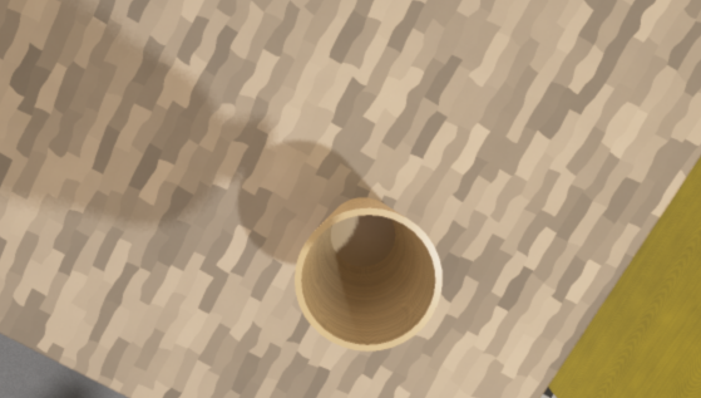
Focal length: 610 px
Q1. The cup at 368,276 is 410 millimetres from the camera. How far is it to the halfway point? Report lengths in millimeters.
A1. That would be 205 millimetres.

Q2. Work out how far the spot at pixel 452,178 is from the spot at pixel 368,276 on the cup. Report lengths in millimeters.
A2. 91 millimetres

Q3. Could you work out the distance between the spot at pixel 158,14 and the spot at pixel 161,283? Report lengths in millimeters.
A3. 185 millimetres

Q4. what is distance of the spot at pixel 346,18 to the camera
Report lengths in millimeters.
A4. Depth: 414 millimetres.

